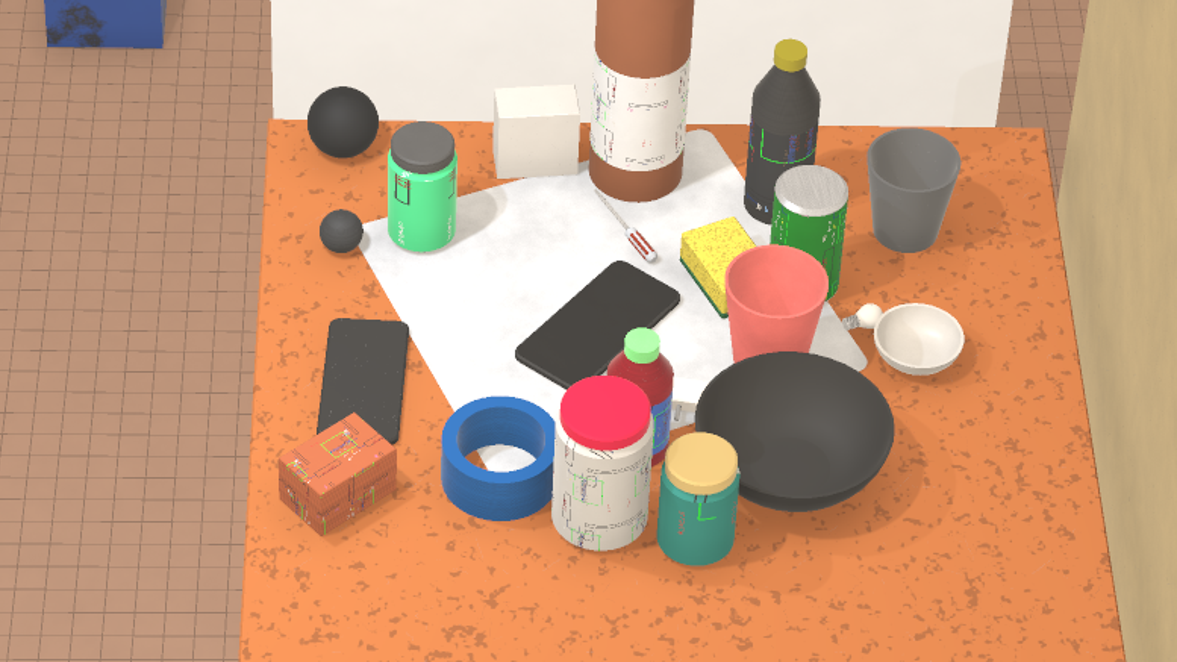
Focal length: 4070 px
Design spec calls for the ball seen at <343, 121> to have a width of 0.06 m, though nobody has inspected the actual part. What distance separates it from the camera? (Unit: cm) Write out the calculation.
True span ≈ 6.4 cm
Opposite edges: (308, 121), (377, 121)
Span in pixels = 377 - 308 = 69 px
Distance from the camera = focal length × true span / span in pixels = 4070 × 6.4 / 69 = 377.5 cm
